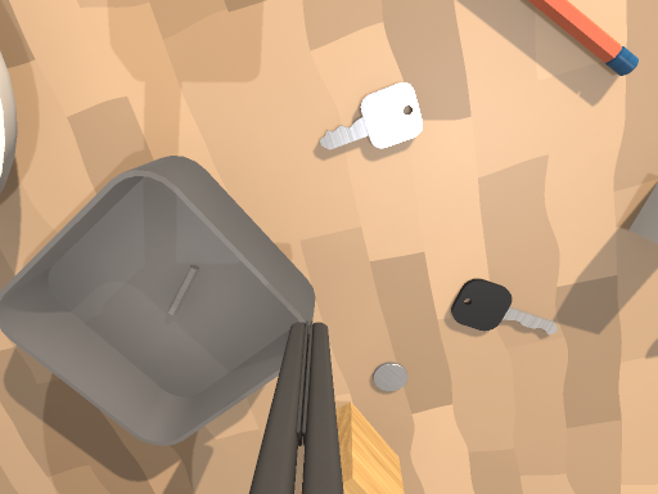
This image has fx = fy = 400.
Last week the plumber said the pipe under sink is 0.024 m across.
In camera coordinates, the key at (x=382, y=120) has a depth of 0.17 m.
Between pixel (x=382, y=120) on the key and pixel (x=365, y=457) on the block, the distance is 0.17 m.
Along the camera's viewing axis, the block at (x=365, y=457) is 0.21 m out.
